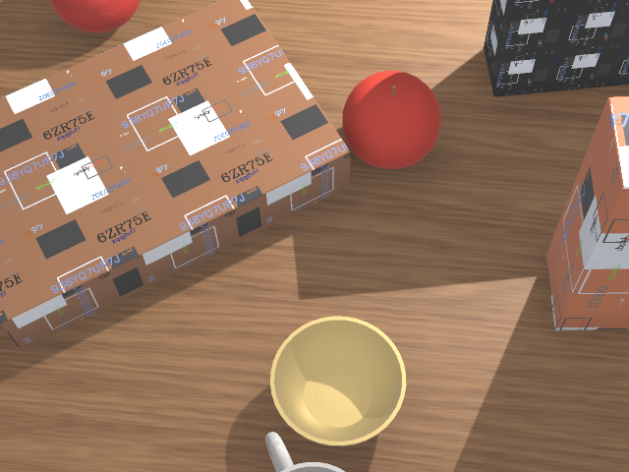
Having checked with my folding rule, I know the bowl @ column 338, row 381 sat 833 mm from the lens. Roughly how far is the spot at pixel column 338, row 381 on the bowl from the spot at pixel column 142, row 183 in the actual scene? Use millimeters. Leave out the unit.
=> 218
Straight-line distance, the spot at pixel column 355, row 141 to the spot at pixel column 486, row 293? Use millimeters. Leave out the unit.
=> 163
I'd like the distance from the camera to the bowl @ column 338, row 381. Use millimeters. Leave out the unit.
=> 833
